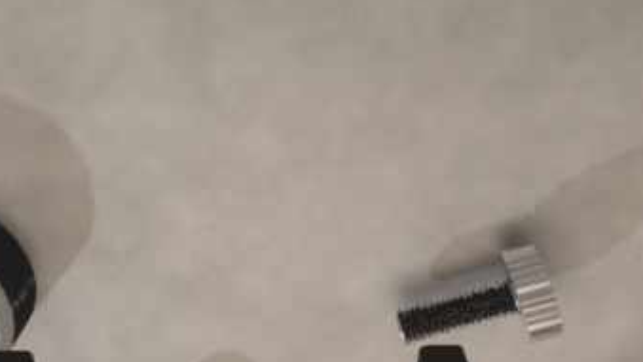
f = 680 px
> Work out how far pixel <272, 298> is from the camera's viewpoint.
30.3 cm
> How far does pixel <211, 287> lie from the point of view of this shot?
30.1 cm
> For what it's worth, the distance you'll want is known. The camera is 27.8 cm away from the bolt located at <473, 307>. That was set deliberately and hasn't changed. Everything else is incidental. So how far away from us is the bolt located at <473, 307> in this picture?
27.8 cm
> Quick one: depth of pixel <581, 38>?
25.5 cm
